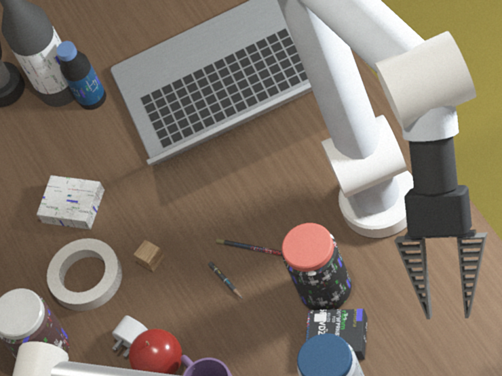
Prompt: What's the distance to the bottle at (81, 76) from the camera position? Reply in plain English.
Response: I'd say 305 centimeters.

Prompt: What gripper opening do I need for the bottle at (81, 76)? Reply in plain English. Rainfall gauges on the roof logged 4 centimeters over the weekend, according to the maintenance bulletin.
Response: roughly 5 centimeters

